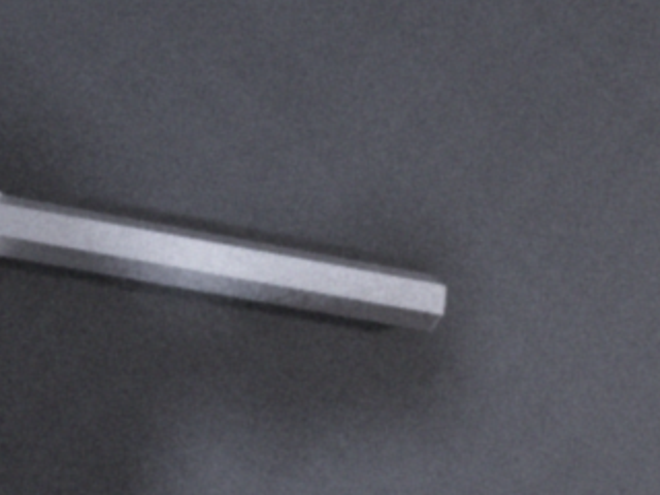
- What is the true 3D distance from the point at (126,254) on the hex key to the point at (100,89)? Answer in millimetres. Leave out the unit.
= 29
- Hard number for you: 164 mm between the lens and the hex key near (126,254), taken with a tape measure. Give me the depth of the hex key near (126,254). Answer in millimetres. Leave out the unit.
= 164
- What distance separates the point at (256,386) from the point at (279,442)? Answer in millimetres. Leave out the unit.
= 9
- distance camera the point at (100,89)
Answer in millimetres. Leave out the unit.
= 175
